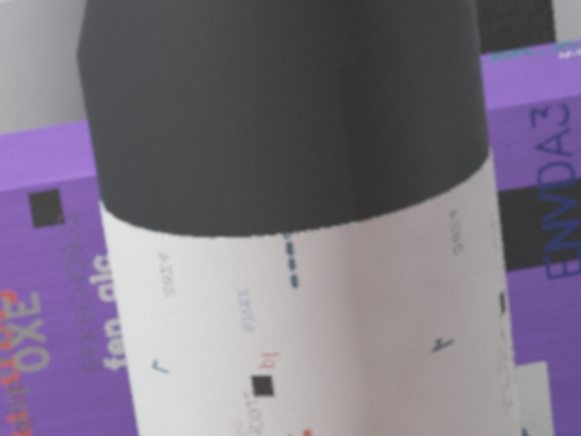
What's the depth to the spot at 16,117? 22.1 inches
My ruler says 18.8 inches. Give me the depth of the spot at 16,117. 18.8 inches
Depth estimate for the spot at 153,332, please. 11.5 inches
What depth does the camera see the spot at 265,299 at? 11.1 inches
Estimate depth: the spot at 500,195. 16.1 inches
